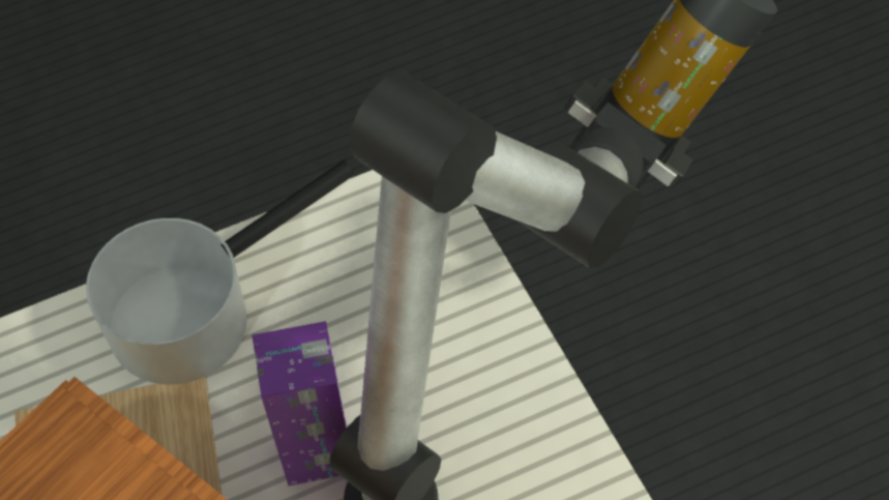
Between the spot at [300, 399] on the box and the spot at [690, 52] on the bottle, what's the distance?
51 cm.
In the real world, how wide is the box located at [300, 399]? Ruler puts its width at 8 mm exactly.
That 8 mm doesn't fit this picture. I'd estimate 8 cm.
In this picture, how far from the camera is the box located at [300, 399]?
139 cm.
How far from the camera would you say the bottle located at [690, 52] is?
136 cm.
